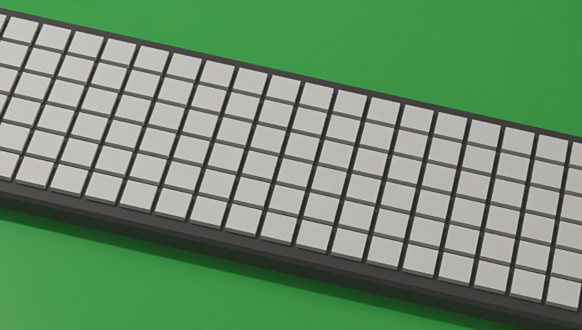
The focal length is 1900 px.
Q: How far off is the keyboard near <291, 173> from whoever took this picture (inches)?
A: 40.2
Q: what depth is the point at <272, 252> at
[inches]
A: 39
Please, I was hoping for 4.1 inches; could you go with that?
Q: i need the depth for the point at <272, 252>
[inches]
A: 39
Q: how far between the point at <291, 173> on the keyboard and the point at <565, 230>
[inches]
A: 5.9
